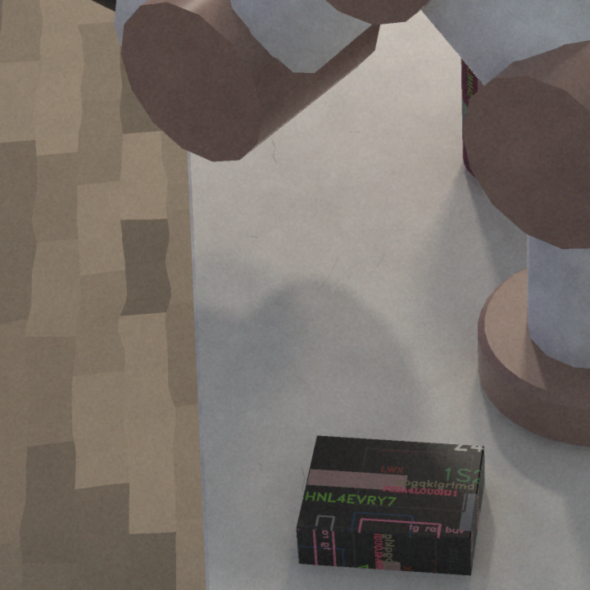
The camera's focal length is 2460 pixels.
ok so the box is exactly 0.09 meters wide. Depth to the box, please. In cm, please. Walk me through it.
Physical span ≈ 9.0 cm (your figure)
Opposite edges: (303, 499), (479, 511)
Span in pixels = √((479 − 303)² + (511 − 499)²) = 176 px
Distance = focal length × physical span ÷ span in pixels = 2460 × 9.0 ÷ 176 = 125.8 cm
